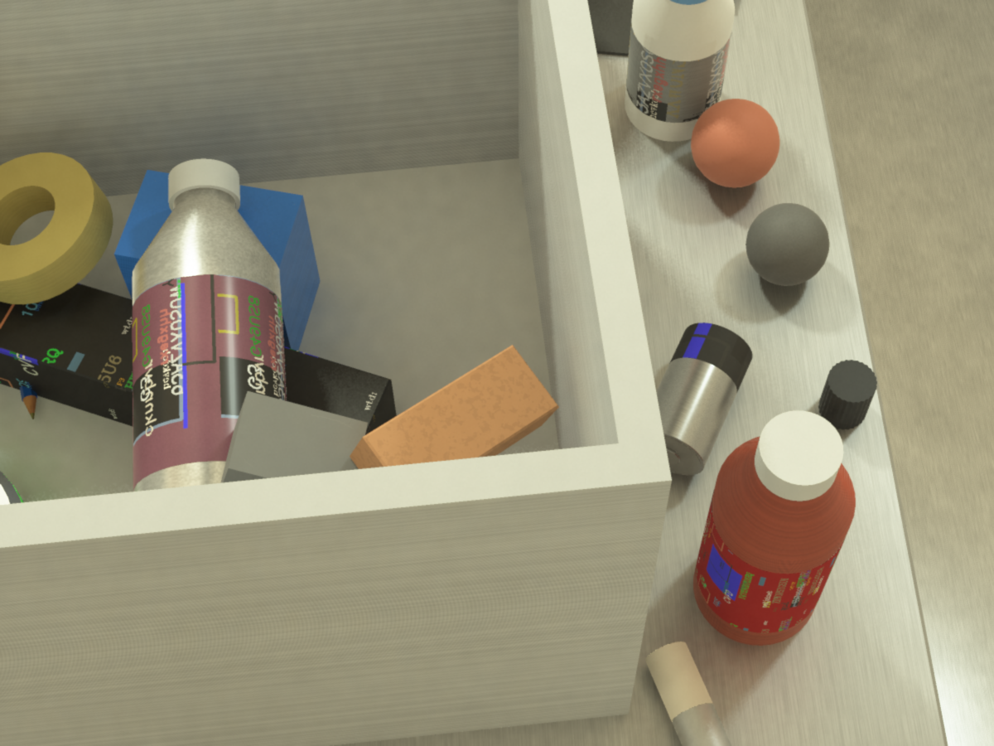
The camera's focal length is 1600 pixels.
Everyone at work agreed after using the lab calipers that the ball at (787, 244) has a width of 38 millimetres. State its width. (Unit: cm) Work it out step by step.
True size = 3.8 cm (from the question)
So the width is 3.8 cm.
